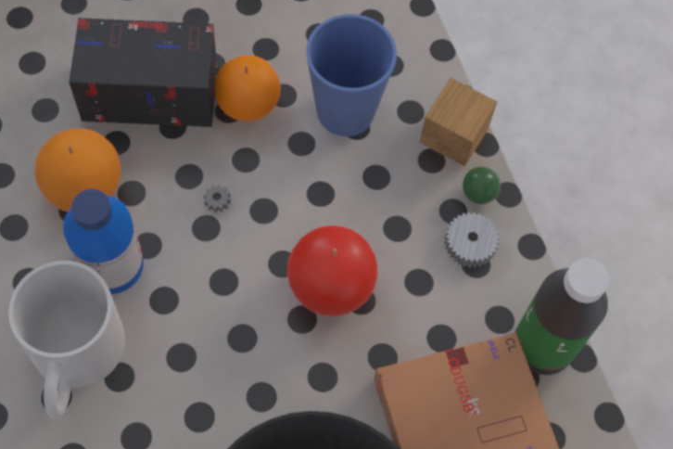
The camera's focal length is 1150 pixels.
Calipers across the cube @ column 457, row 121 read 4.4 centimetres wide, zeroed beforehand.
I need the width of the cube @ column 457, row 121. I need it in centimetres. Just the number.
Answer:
4.4
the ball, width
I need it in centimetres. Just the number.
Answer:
2.7
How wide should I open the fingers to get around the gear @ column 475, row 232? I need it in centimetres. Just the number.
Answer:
3.9
